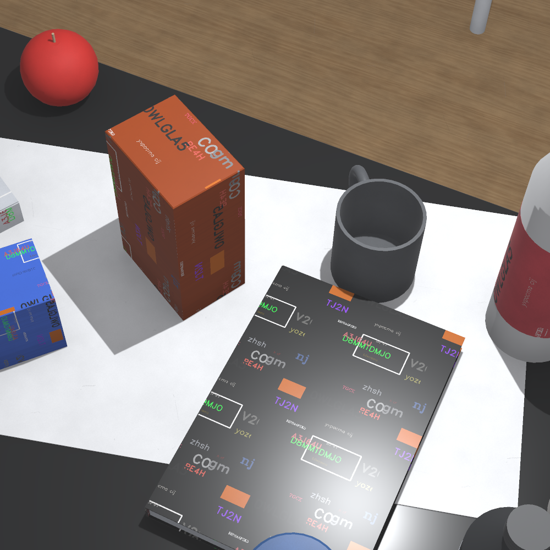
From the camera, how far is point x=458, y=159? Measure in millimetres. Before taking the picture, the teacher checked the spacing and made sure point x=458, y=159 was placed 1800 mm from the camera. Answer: 1800 mm.
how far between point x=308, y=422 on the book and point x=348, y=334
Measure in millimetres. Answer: ~85 mm.
